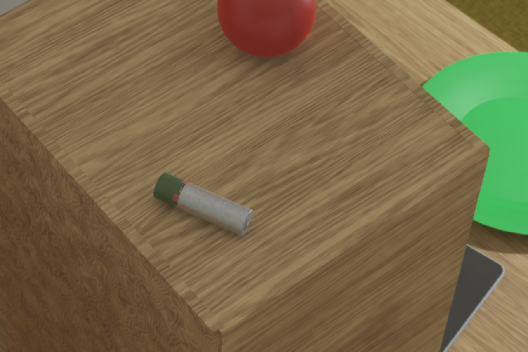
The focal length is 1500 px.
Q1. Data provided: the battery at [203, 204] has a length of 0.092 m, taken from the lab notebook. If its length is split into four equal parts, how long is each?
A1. 0.023 m

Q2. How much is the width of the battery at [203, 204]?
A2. 0.024 m

